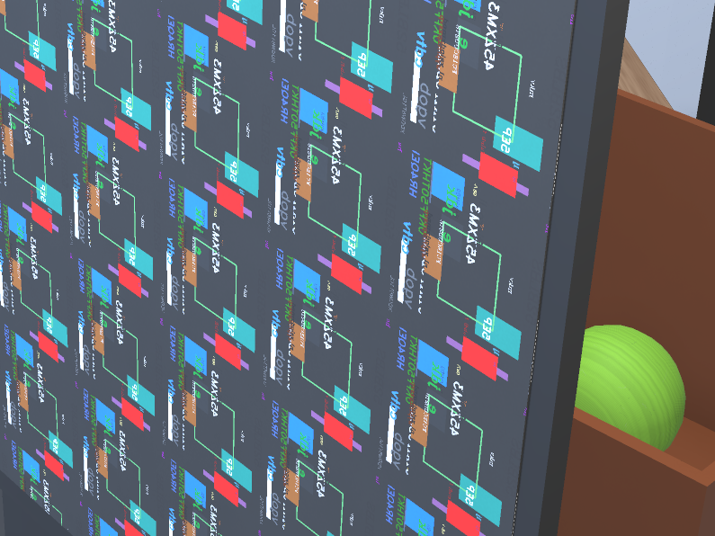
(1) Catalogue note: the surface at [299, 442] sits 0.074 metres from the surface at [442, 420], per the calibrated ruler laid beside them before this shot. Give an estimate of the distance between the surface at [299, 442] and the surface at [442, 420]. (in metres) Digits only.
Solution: 0.074
